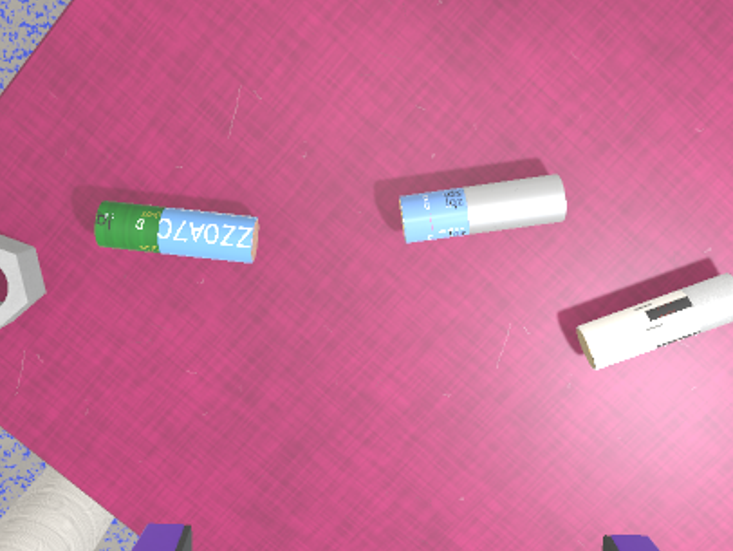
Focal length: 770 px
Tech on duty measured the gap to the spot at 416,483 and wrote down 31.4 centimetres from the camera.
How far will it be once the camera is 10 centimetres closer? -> 21.4 centimetres
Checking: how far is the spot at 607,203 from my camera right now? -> 29.1 centimetres
